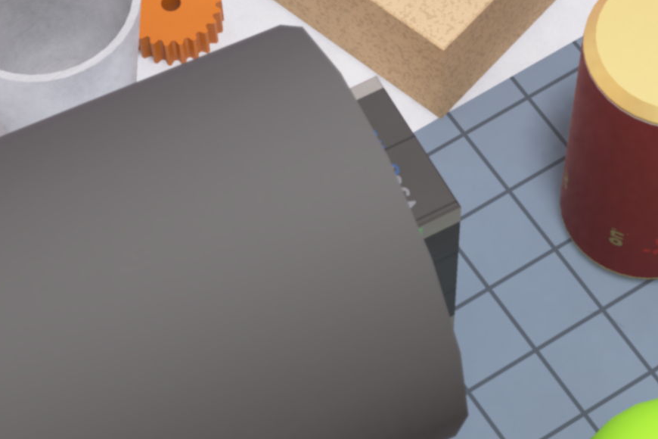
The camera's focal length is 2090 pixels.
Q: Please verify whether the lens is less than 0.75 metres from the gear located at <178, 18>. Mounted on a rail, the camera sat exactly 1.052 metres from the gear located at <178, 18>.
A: no
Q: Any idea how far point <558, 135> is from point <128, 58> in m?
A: 0.219 metres
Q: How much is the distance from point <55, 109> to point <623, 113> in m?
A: 0.266 metres
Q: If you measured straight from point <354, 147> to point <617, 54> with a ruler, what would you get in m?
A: 0.409 metres
